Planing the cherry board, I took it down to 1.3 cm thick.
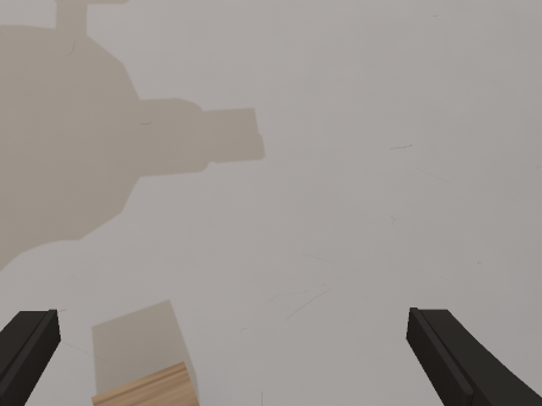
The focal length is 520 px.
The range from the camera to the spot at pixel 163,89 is 28.3 cm.
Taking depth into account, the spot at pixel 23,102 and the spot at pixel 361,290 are 19.8 cm apart.
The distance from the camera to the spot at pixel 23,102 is 26 cm.
